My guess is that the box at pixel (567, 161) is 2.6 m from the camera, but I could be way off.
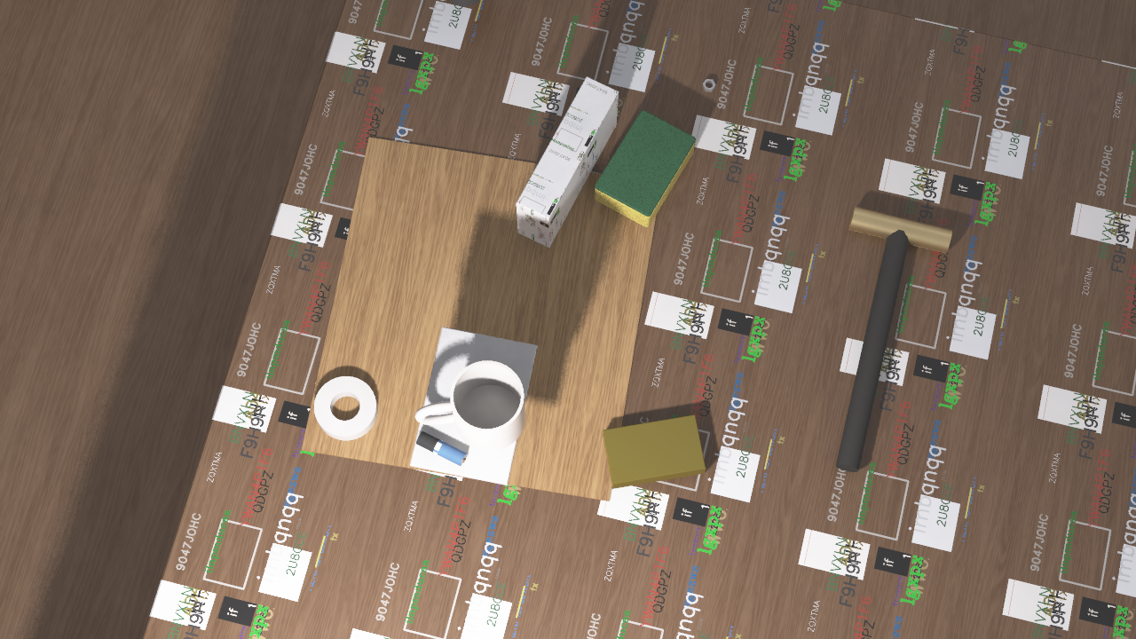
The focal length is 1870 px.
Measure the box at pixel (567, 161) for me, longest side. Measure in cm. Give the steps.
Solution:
Depth: about 204.2 cm
Edge pixels: (526, 236), (608, 87)
Size in the image = sqrt((608 - 526)^2 + (236 - 87)^2) = 170 px
Physical size = depth * size in the image / focal length = 204.2 * 170 / 1870 = 18.6 cm
